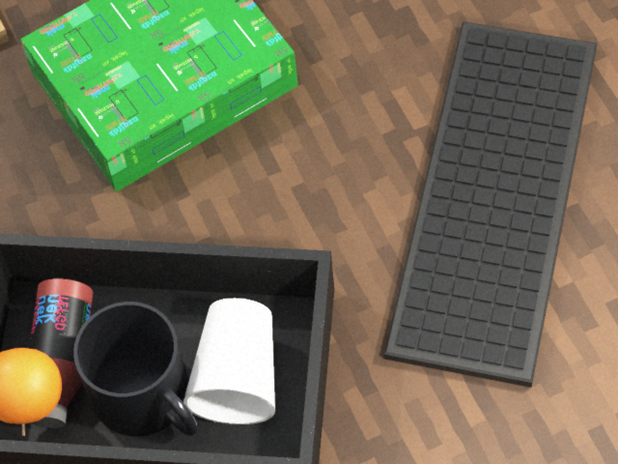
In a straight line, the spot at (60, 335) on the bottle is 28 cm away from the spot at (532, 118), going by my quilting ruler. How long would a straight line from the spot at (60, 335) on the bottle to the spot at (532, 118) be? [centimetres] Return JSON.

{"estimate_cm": 28}

